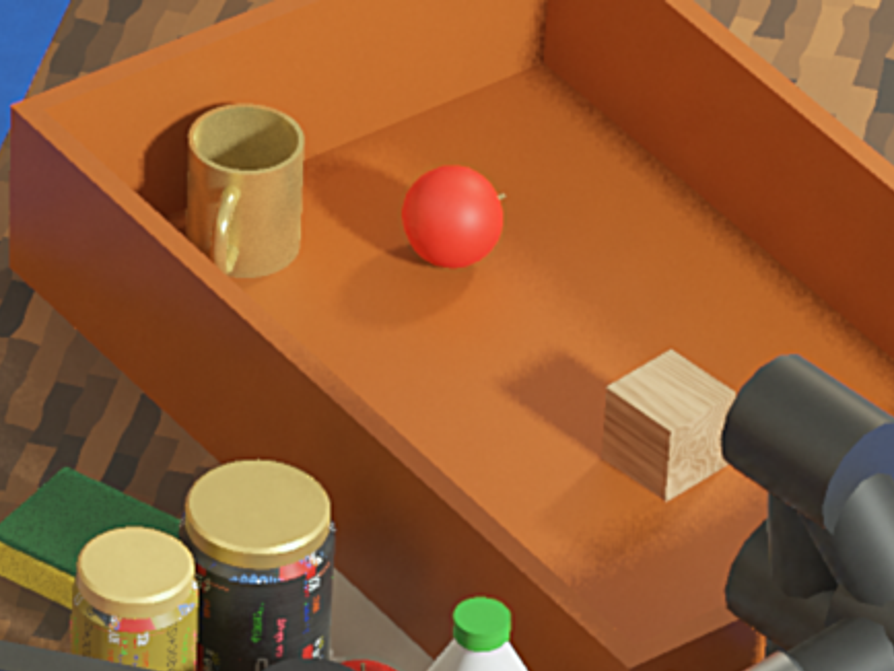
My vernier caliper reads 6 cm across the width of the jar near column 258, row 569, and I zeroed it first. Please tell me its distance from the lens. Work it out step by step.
Physical size ≈ 6.0 cm (your figure)
Endpoints: (195, 579), (332, 563)
Size in the image = √((332 − 195)² + (579 − 563)²) = 138 px
Focal length ≈ 8180 px
Depth = focal length × physical size ÷ size in the image = 8180 × 6.0 ÷ 138 = 355.7 cm
